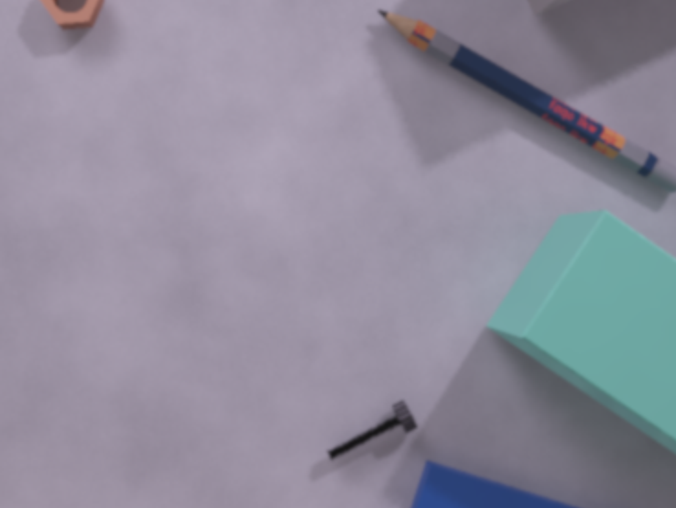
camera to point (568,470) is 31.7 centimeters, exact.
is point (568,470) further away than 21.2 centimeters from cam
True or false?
true
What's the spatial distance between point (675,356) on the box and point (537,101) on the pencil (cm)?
around 8.8 centimeters
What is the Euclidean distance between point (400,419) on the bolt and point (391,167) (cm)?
around 7.8 centimeters
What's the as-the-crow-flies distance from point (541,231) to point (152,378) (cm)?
around 13 centimeters
